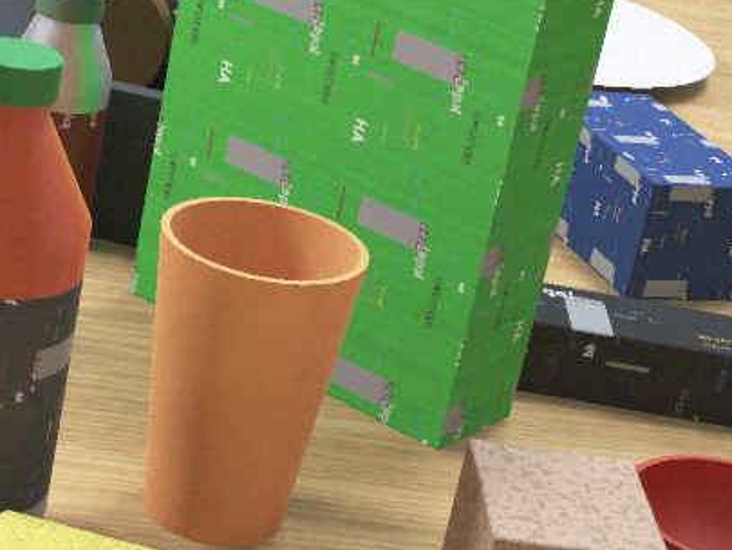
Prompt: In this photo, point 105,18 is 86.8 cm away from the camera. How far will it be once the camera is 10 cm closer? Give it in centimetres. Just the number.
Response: 76.8

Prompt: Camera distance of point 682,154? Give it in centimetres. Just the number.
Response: 83.6

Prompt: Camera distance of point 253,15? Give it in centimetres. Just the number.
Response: 67.8

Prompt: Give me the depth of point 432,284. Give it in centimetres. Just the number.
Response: 65.9

